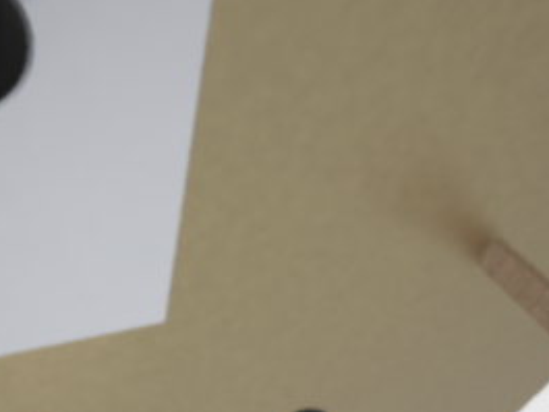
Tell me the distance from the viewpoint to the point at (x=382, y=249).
Around 96 inches
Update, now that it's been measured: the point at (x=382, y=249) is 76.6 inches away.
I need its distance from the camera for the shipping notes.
76.6 inches
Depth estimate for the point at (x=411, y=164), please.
Around 67.2 inches
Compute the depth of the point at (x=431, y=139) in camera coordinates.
Around 65.9 inches
